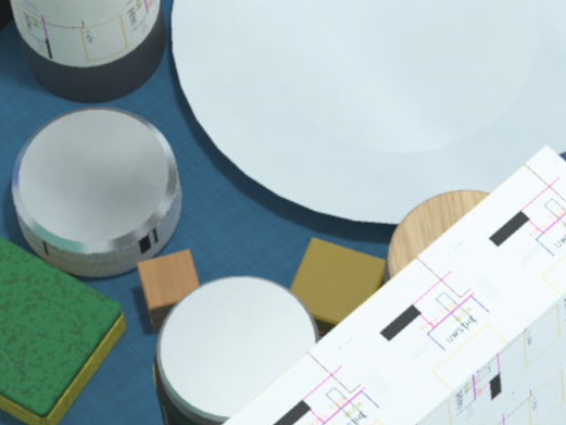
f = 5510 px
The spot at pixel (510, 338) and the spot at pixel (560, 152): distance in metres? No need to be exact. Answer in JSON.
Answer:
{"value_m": 0.4}
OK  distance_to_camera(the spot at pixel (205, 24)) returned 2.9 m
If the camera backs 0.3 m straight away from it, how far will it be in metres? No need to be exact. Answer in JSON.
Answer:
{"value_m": 3.2}
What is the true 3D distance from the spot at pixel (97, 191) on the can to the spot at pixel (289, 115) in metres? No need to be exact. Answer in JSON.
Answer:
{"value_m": 0.1}
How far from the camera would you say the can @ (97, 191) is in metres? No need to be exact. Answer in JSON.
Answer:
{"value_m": 2.8}
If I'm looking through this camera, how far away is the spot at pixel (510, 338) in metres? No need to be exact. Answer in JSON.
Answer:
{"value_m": 2.5}
